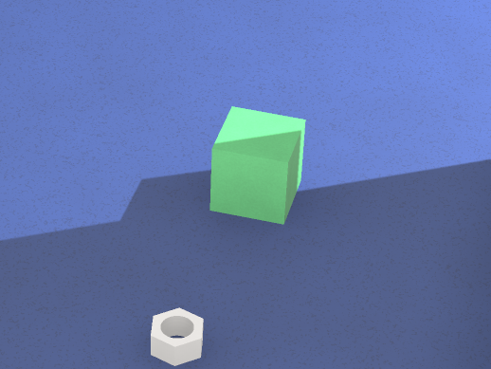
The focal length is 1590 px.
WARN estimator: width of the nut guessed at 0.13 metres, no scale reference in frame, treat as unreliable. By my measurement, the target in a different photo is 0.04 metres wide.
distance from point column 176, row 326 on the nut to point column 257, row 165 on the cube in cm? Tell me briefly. Looks like 8.4cm.
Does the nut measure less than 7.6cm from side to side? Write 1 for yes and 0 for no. 1
